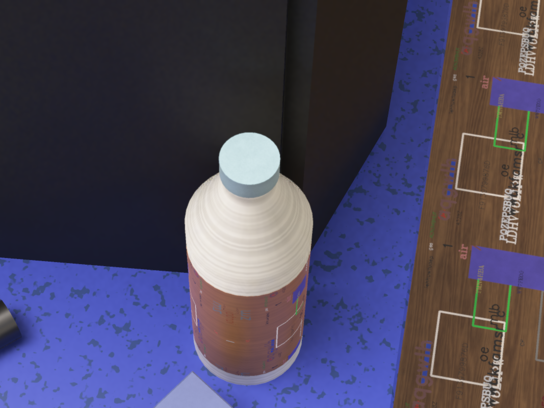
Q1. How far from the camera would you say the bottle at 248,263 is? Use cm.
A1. 69 cm.

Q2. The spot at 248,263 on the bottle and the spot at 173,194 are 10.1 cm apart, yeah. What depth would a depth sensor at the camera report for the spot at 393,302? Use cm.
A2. 85 cm.

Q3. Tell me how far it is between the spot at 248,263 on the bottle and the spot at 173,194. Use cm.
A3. 10.1 cm.

